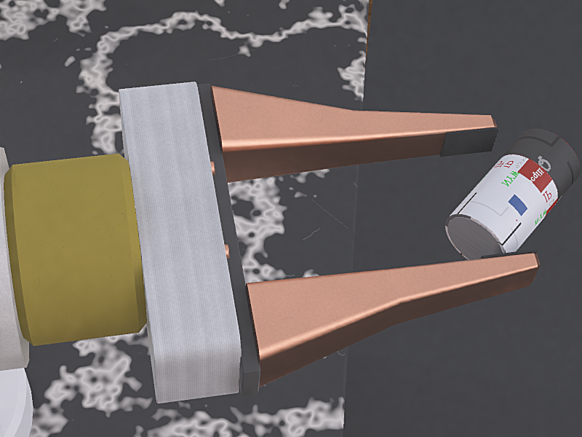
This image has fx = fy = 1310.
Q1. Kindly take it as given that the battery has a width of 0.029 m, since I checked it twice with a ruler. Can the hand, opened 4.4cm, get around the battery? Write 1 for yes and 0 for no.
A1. 1

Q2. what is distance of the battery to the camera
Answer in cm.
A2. around 52cm

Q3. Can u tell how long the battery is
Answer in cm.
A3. around 6.3cm

